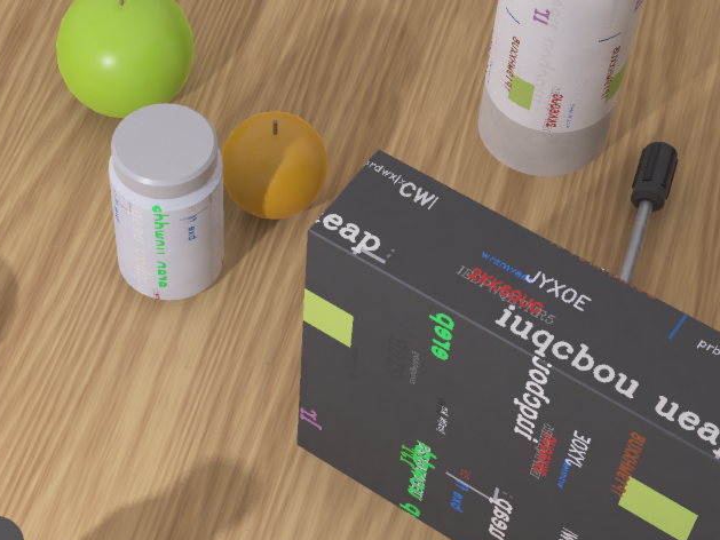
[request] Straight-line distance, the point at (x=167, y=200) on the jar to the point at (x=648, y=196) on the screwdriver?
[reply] Approximately 11.2 inches.
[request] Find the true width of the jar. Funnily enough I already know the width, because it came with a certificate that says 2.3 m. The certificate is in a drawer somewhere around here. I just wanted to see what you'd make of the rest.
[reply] It looks closer to 2.3 inches, so I'd double-check that 2.3 m.
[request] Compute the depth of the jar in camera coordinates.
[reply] Approximately 36.2 inches.
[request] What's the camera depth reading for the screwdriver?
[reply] Approximately 39.5 inches.
